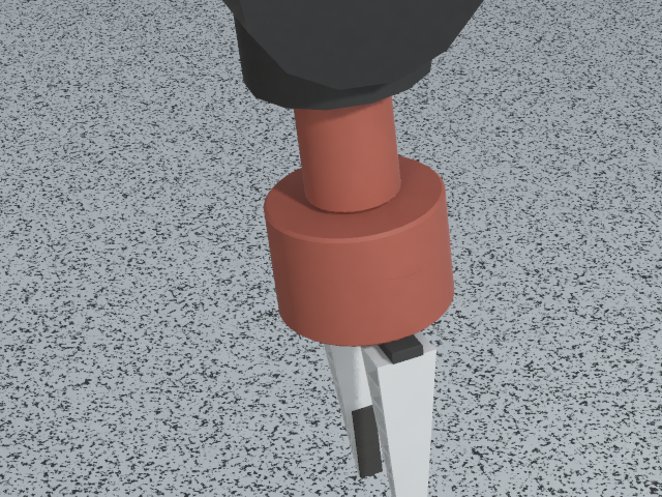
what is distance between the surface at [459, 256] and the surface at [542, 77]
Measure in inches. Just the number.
30.5

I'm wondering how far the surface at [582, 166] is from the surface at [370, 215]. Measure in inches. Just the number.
92.1

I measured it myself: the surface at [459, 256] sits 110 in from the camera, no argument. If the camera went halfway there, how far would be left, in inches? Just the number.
55

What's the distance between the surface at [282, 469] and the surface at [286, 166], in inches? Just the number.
36.8

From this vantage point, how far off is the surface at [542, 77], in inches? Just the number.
136.1

